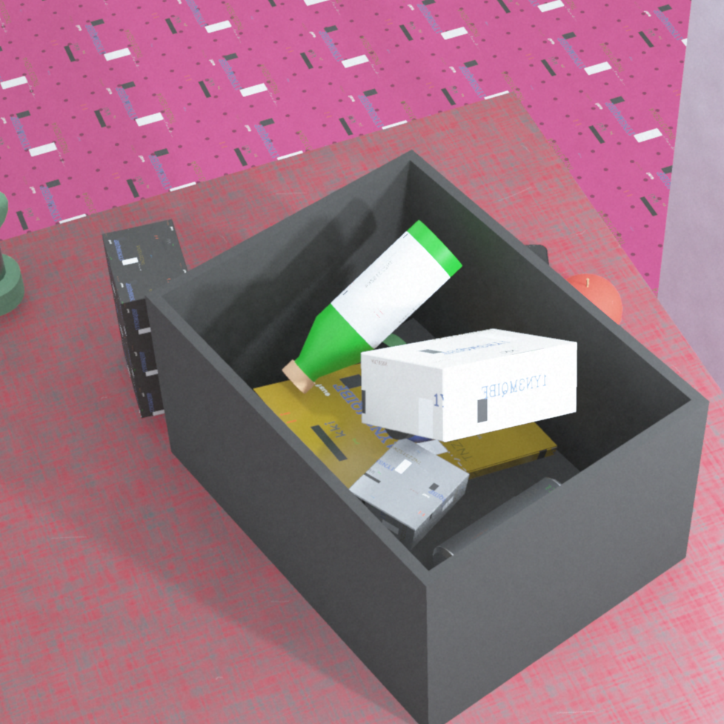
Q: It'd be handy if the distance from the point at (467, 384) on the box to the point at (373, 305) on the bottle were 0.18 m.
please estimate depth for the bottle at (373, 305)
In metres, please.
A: Approx. 1.74 m.
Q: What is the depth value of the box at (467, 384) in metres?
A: Approx. 1.58 m.
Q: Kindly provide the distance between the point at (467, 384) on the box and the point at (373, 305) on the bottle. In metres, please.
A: Approx. 0.19 m.
